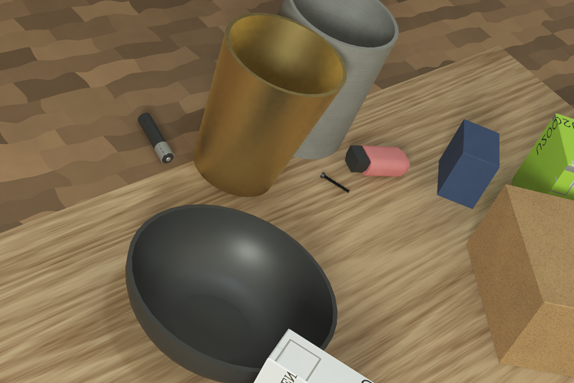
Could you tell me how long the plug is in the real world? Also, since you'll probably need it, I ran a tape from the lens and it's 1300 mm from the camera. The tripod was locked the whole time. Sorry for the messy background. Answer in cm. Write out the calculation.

Distance ≈ 130.0 cm (from the question)
Edges: (345, 159), (409, 162)
Size in the image = √((409 - 345)² + (162 - 159)²) = 64 px
Focal length ≈ 1290 px
Physical size = distance · size in the image / focal length = 130.0 · 64 / 1290 = 6.4 cm
